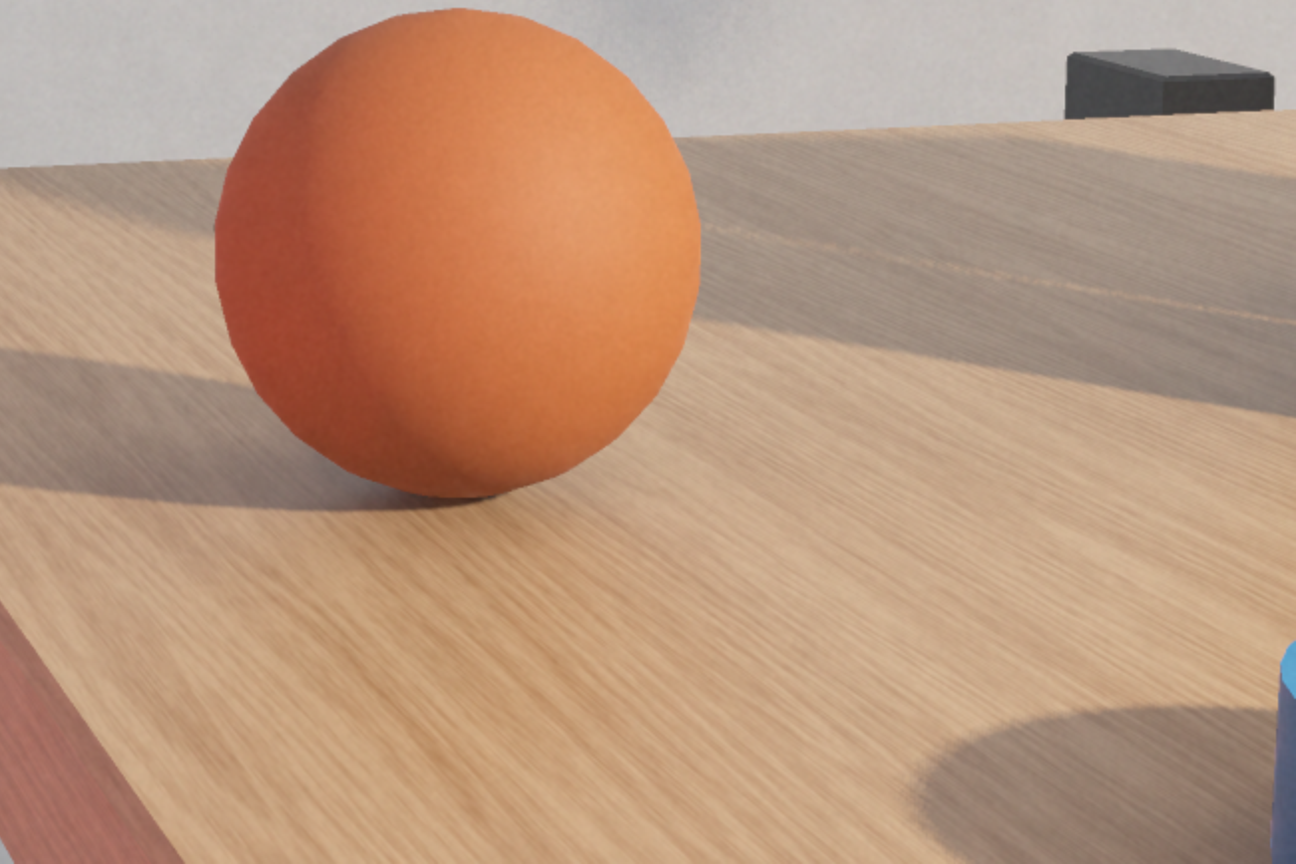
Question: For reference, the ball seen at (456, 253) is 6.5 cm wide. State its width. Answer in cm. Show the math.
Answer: Actual size = 6.5 cm (given)
So the width is 6.5 cm.
